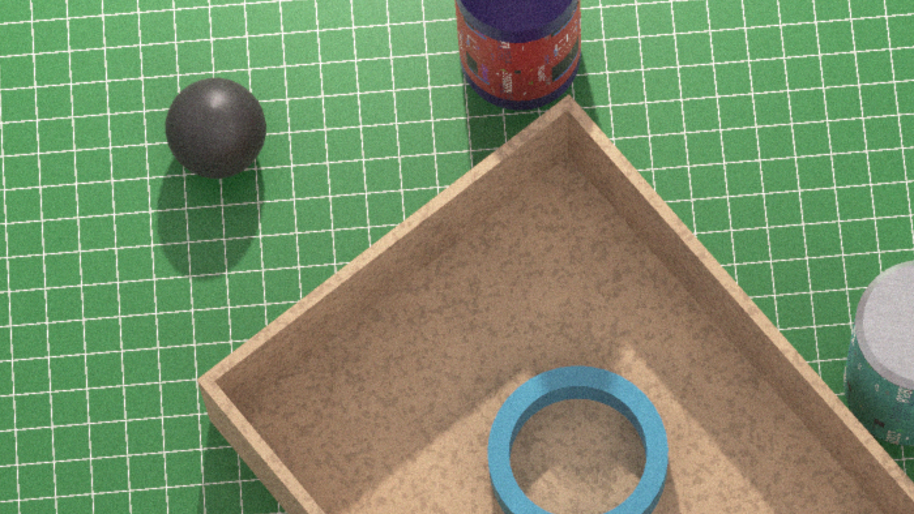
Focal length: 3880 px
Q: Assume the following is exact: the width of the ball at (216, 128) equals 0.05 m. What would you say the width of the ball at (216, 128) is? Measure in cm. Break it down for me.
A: Real size = 5.0 cm (your figure)
There's nothing to calculate: the width is 5.0 cm.
